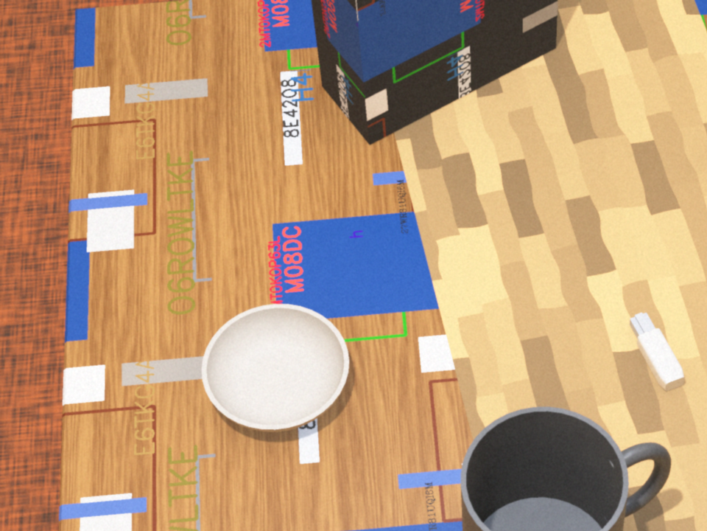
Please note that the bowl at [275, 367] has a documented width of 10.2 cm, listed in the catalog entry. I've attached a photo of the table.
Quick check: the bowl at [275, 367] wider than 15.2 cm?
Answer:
No.
